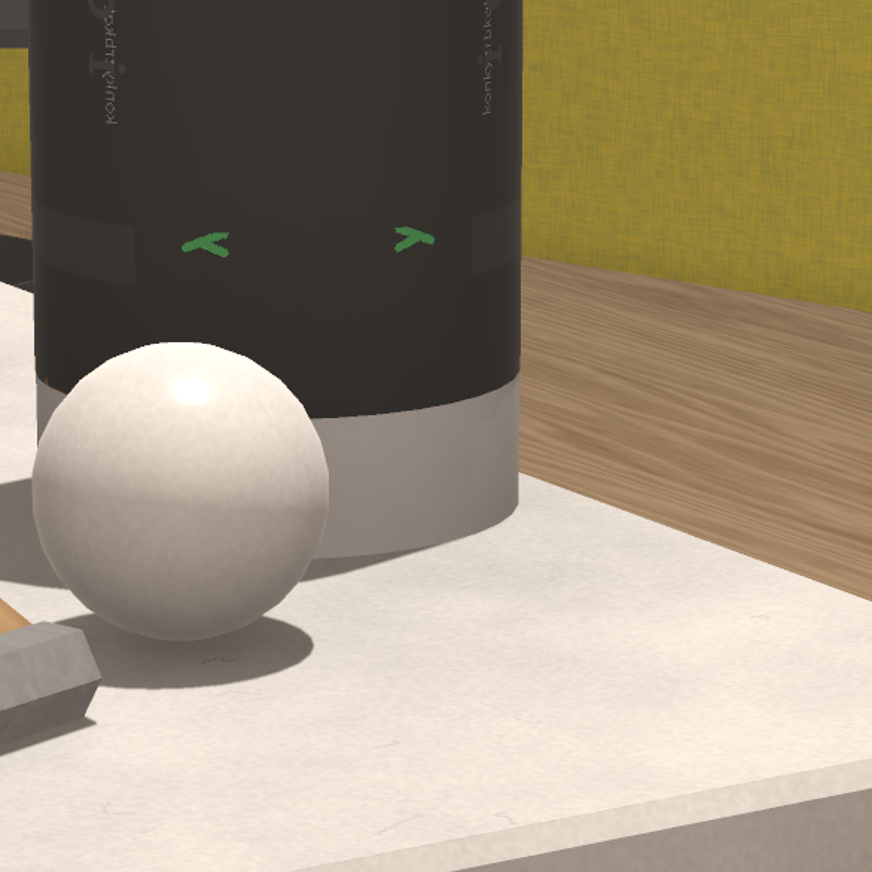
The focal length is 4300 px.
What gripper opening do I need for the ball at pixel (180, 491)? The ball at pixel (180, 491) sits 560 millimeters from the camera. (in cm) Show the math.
Depth ≈ 56.0 cm (your figure)
Opposite edges: (33, 491), (328, 491)
Span in the image = 328 - 33 = 295 px
Real span = depth · span in the image / focal length = 56.0 · 295 / 4300 = 3.8 cm
